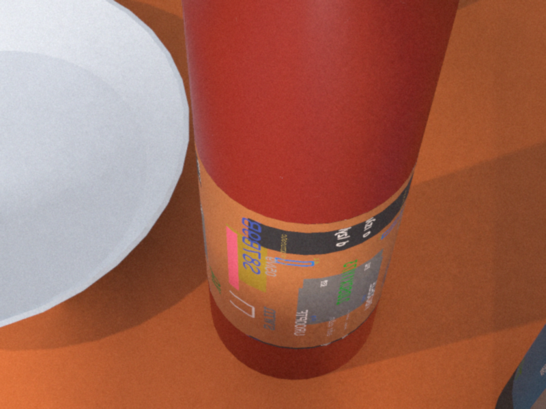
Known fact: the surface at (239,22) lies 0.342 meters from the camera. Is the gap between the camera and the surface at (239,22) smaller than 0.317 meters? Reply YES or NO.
NO
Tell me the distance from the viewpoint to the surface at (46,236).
roughly 0.653 meters
